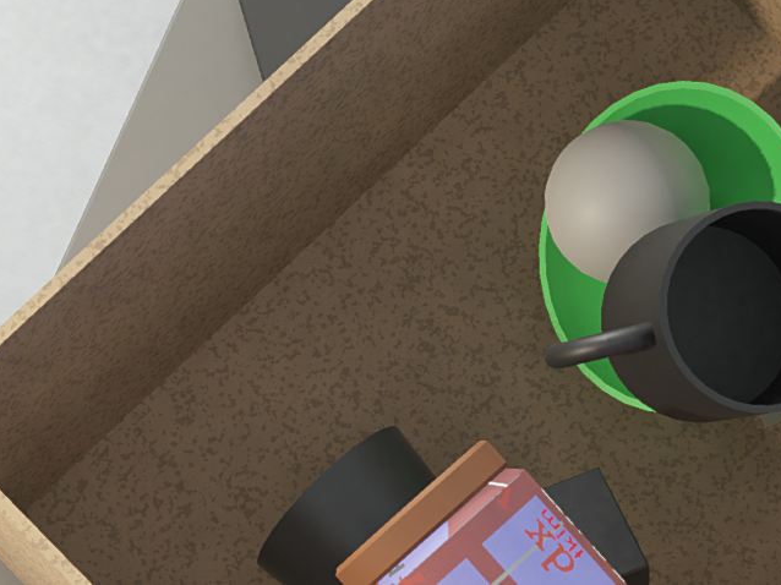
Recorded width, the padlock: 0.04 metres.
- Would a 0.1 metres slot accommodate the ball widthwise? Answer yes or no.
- Yes
